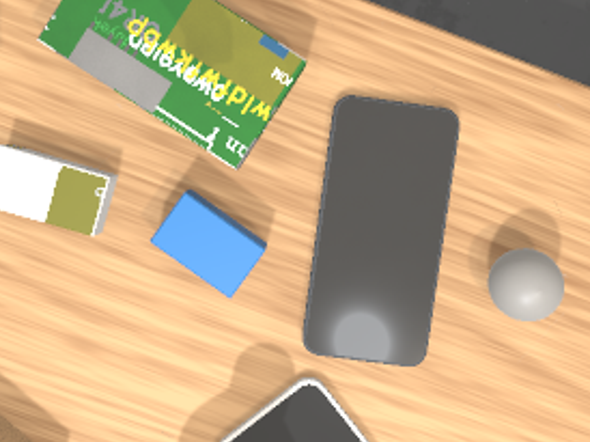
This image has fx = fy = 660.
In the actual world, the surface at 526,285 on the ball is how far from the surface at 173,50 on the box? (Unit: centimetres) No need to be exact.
22

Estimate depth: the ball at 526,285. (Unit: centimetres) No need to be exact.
35

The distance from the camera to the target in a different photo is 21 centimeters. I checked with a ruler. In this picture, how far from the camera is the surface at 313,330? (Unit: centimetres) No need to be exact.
38

